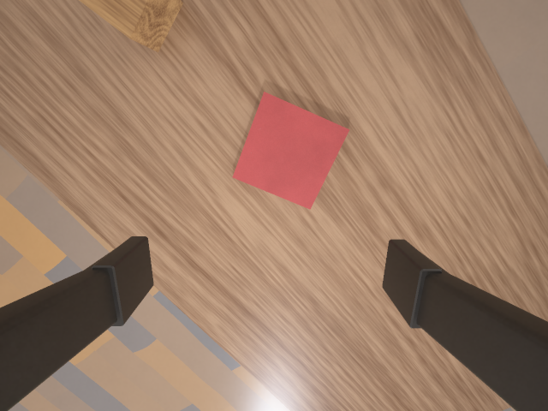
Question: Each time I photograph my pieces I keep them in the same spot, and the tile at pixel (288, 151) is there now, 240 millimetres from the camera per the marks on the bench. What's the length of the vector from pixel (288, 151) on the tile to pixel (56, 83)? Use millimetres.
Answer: 215 millimetres.

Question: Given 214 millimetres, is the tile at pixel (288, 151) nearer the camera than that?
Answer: No.

